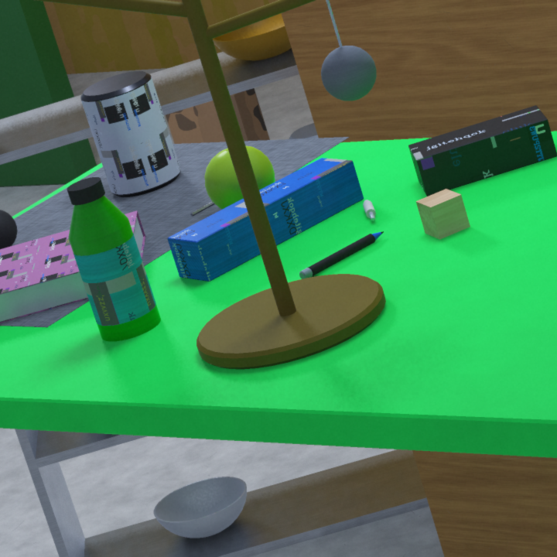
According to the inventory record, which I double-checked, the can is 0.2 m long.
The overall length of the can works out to 0.2 m.
